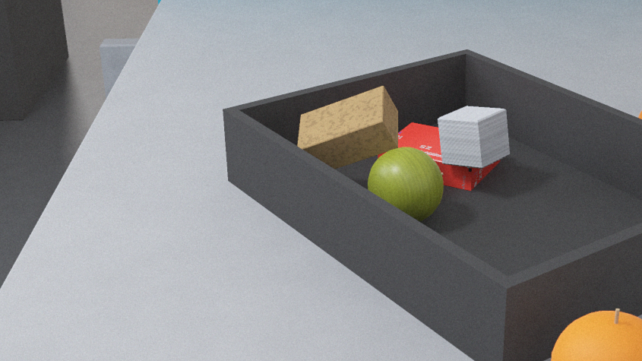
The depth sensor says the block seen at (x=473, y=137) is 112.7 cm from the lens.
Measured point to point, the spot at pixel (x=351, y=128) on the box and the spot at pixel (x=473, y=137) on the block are 13.7 cm apart.
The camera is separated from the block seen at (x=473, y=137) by 112.7 cm.
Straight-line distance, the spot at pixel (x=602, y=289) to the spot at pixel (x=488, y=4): 104.6 cm.
